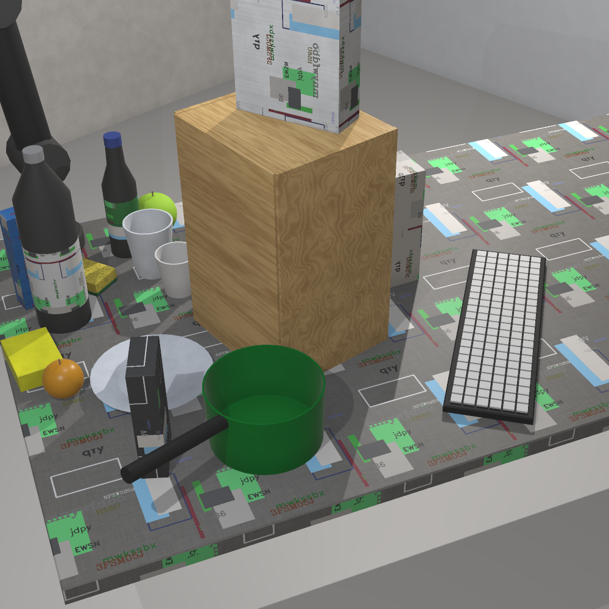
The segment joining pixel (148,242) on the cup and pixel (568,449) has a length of 5 feet.
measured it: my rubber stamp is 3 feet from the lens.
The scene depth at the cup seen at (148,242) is 5 feet.
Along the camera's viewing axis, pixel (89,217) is 12 feet out.
